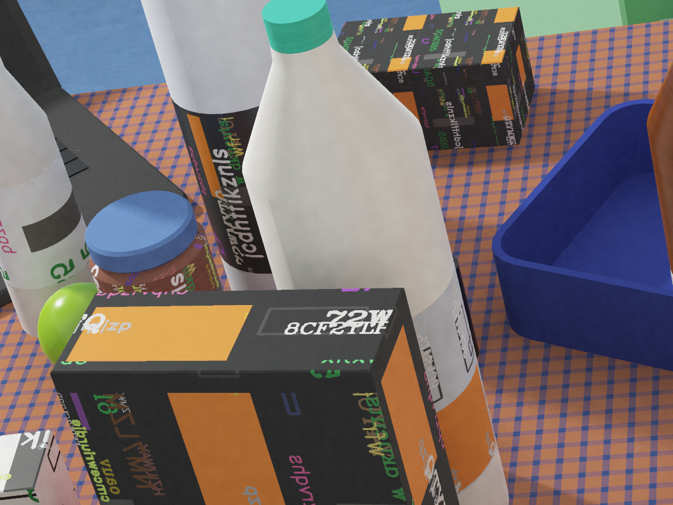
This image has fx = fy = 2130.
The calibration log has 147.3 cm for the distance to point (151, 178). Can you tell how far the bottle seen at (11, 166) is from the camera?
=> 128.8 cm
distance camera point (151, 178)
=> 147.3 cm
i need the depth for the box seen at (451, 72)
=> 140.2 cm
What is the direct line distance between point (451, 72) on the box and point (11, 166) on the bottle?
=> 30.3 cm
